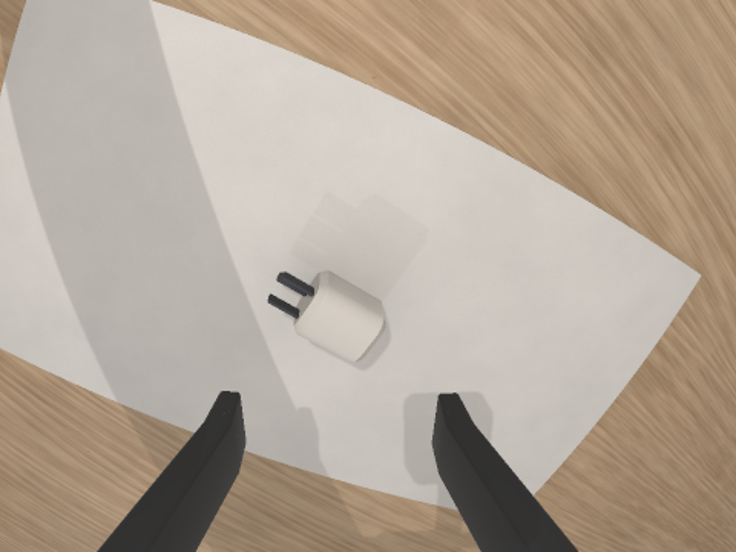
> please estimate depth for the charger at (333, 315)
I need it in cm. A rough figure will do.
21cm.
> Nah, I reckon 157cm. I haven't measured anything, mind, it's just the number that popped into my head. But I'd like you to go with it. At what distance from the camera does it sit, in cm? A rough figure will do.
21cm.
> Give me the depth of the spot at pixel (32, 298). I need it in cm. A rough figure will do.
23cm.
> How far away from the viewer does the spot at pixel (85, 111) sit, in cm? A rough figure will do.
19cm.
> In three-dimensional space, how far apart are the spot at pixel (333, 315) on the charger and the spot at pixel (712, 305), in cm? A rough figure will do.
23cm.
